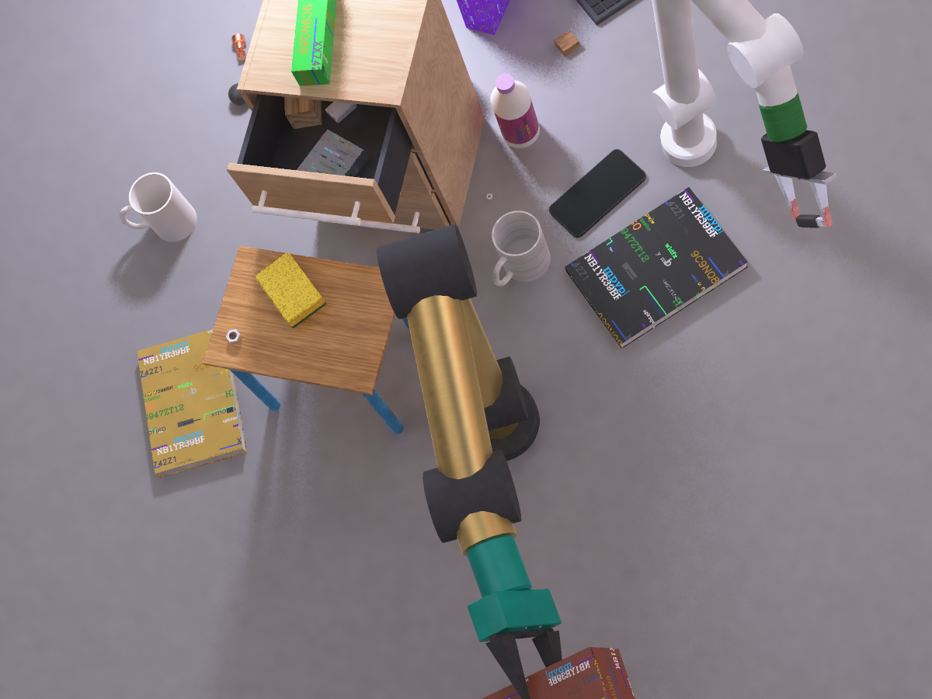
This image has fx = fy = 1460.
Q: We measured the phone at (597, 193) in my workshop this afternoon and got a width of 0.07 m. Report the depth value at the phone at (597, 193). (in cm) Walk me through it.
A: True span ≈ 7.0 cm (given)
Endpoints: (583, 177), (611, 209)
Apparent span = √((611 − 583)² + (209 − 177)²) = 43 px
Distance = focal length × true span ÷ apparent span = 1460 × 7.0 ÷ 43 = 237.7 cm
